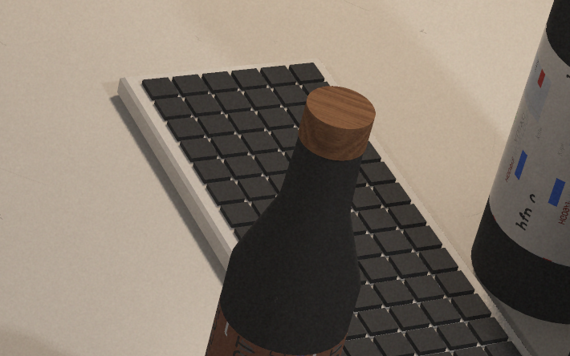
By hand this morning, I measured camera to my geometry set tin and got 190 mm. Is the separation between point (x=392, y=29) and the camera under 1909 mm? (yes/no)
Yes.
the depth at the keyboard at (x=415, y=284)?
Around 1269 mm.
